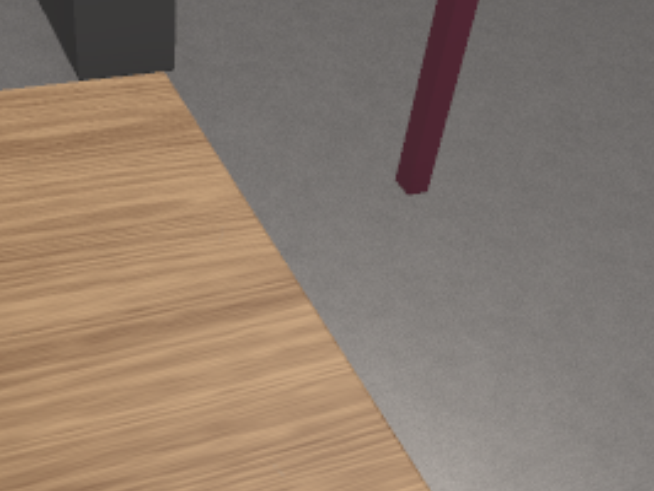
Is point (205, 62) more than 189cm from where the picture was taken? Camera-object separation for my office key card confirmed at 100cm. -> Yes.
